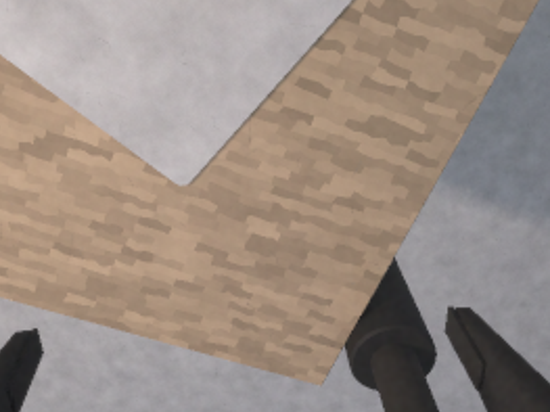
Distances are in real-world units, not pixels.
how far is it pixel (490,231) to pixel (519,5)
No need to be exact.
Looks like 121 cm.

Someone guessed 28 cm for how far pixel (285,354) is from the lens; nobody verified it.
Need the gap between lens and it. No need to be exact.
Its depth is about 63 cm.

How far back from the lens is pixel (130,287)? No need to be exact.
The camera is 58 cm from pixel (130,287).

